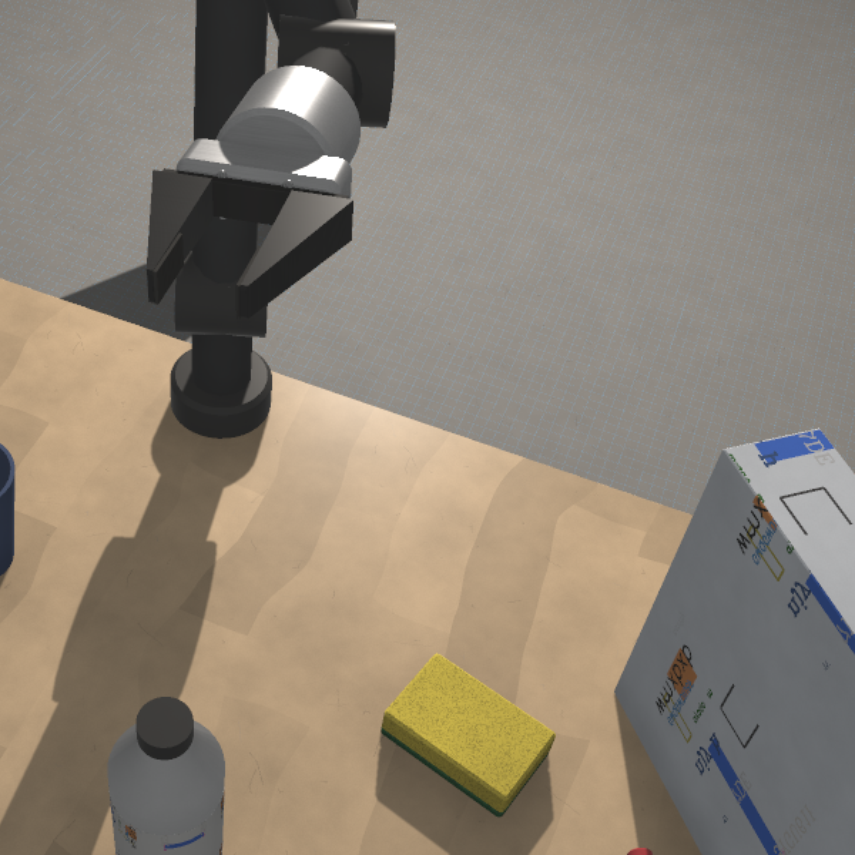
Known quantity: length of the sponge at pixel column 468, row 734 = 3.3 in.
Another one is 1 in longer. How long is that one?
4.3 in.
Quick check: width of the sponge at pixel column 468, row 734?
~2.2 in.
